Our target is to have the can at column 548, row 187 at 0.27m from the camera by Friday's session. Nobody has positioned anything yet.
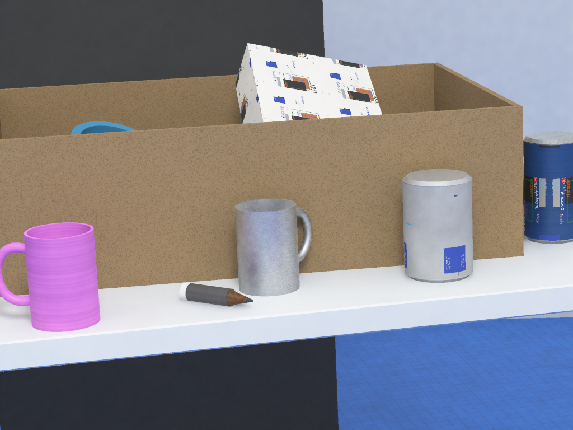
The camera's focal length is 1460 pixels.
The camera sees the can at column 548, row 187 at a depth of 1.67m.
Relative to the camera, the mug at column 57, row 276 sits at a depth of 1.43m.
